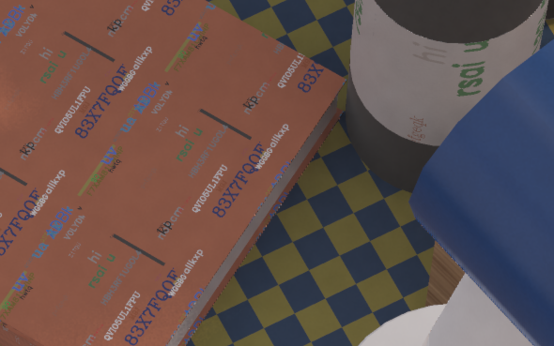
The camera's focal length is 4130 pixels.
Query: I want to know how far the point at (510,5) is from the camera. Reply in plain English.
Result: The depth is 1.2 meters.
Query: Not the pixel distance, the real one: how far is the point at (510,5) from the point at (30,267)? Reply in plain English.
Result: I get 0.2 meters.
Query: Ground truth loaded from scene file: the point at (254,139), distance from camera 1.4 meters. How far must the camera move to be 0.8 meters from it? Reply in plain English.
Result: It works out to 0.6 meters.
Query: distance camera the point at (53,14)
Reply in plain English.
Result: It's 1.4 meters away.
